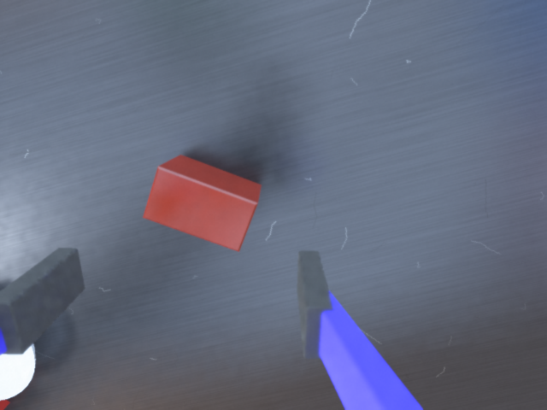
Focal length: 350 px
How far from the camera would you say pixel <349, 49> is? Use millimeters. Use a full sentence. Pixel <349, 49> sits 206 millimeters from the camera.
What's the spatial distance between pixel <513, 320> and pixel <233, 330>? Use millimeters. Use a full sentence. Measured point to point, pixel <513, 320> and pixel <233, 330> are 203 millimeters apart.
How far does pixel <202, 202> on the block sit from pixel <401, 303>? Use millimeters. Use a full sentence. Taking depth into account, pixel <202, 202> on the block and pixel <401, 303> are 162 millimeters apart.
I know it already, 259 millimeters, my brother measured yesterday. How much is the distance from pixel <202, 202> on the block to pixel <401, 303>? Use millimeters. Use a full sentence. The straight-line distance between pixel <202, 202> on the block and pixel <401, 303> is 259 millimeters.
